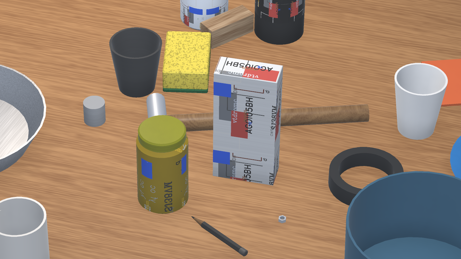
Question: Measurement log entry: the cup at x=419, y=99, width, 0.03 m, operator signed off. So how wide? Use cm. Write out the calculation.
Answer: Actual span = 3.0 cm (as stated)
Answer: 3.0 cm
